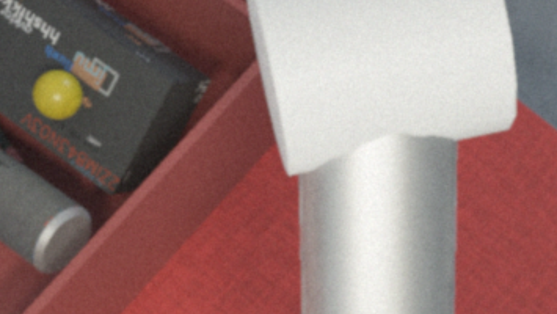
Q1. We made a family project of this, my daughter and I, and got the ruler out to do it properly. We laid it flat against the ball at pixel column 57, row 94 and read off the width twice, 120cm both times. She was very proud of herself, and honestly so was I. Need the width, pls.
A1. Roughly 3.3cm. The 120cm figure must have the wrong number or unit.

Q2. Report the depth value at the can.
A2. 114.3cm

